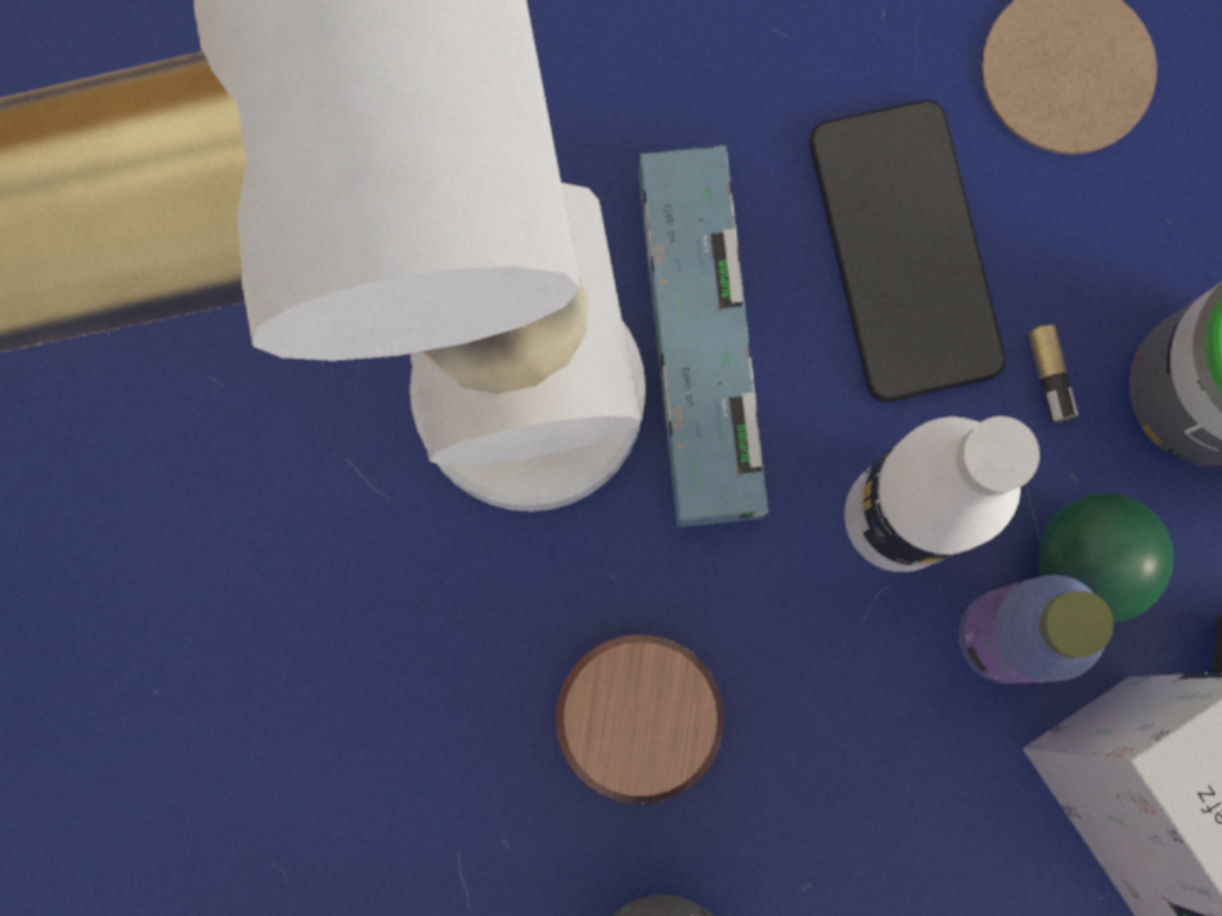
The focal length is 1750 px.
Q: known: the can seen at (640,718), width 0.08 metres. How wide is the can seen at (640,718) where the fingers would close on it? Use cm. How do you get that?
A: True span ≈ 8.0 cm (as stated)
So the width is 8.0 cm.
